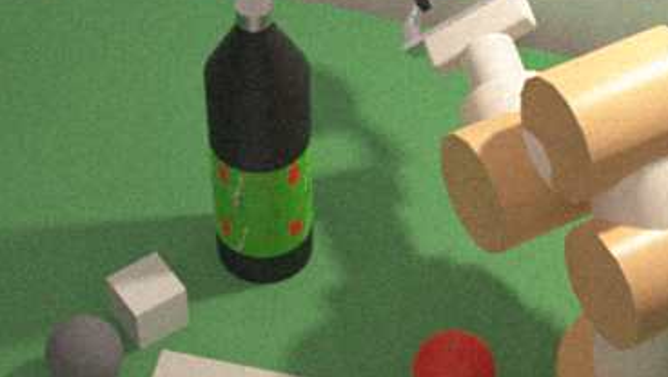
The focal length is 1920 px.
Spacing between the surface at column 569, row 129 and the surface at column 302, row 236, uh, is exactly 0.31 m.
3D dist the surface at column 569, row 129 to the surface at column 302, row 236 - 0.31 m
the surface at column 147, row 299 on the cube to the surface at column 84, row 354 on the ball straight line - 0.07 m
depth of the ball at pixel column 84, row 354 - 1.48 m
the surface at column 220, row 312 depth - 1.57 m
